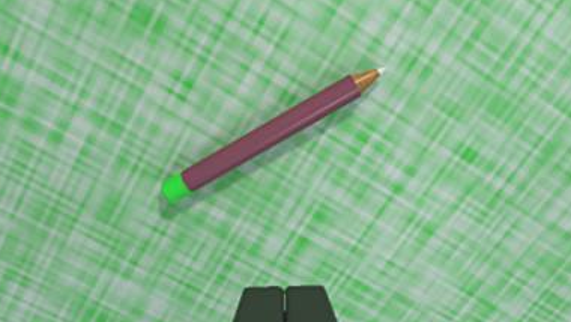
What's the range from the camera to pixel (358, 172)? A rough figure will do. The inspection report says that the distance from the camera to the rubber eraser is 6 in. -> Approximately 9 in.
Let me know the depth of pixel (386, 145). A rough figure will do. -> Looks like 9 in.
